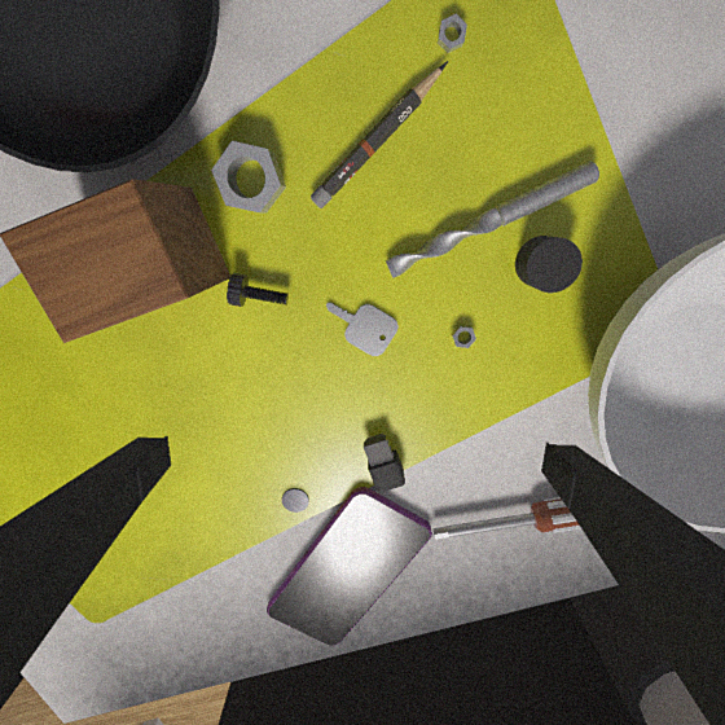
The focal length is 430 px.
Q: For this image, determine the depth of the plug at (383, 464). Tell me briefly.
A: About 28.8 centimetres from the camera.
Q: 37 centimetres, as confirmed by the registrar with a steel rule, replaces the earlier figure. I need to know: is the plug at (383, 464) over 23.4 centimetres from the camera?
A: Yes
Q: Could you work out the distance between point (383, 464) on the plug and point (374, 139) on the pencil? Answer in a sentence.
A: It comes to 25.1 centimetres.
